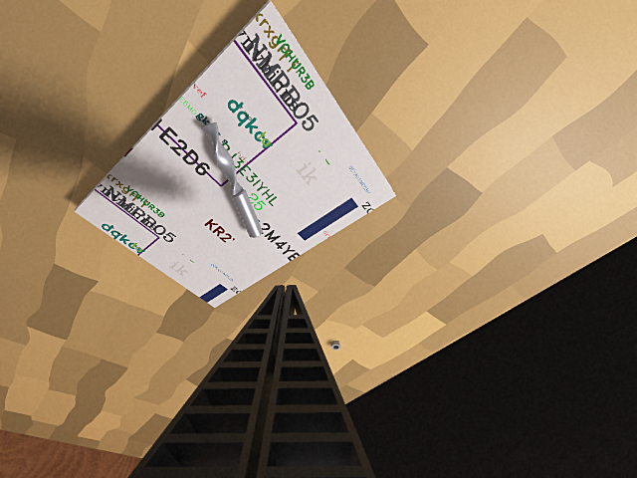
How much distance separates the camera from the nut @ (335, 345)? roughly 29 centimetres
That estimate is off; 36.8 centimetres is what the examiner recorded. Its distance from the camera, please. 36.8 centimetres
